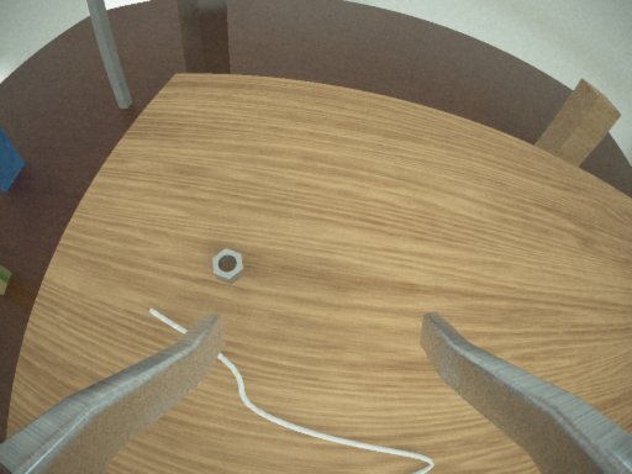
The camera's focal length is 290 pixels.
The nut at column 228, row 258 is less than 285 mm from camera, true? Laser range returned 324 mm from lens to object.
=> no
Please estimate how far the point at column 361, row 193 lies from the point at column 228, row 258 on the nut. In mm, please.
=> Straight line: 204 mm.
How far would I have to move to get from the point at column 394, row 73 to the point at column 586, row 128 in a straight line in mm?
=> I get 1843 mm.
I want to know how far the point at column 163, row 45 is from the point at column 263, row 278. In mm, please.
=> Straight line: 3557 mm.
